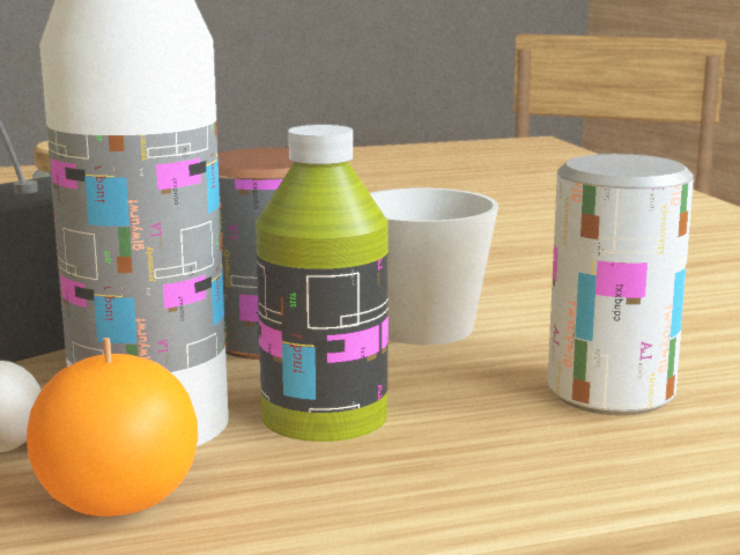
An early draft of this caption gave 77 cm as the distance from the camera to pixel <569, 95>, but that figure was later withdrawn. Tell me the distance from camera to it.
238.5 cm
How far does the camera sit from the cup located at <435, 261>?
65 cm
